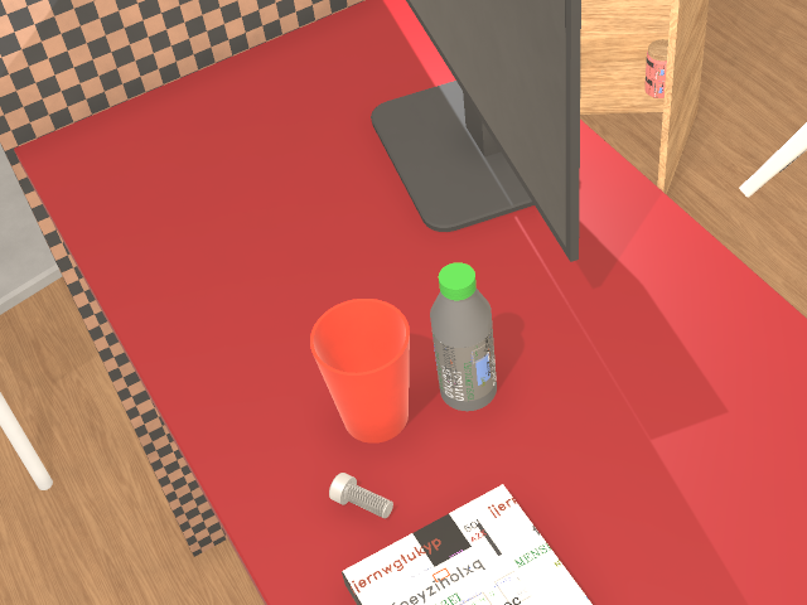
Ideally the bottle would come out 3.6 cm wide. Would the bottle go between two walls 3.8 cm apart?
no
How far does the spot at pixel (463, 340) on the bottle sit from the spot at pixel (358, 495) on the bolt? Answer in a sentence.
From the spot at pixel (358, 495) on the bolt to the spot at pixel (463, 340) on the bottle it is 15.6 cm.
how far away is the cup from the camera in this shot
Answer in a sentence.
The range from the camera to the cup is 104.7 cm.
